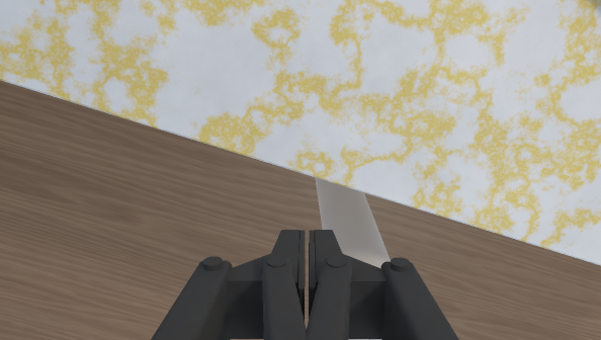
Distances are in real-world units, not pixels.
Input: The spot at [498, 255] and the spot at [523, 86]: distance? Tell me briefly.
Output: 112.6 centimeters
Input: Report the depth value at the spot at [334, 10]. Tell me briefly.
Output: 45.3 centimeters or so.
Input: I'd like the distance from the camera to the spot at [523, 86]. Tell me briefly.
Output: It's roughly 47.5 centimeters from the lens.
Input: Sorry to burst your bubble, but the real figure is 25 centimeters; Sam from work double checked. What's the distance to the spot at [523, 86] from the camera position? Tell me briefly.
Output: You said it's 25 centimeters.
